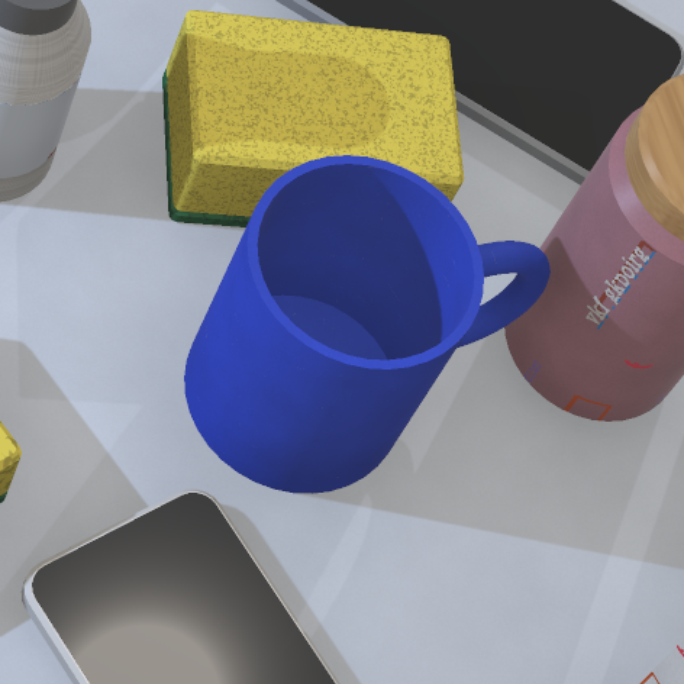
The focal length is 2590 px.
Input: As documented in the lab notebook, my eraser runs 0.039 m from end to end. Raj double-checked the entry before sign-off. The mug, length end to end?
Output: 0.109 m.
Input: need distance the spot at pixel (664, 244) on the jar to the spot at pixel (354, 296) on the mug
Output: 0.116 m.
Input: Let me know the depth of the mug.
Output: 0.827 m.
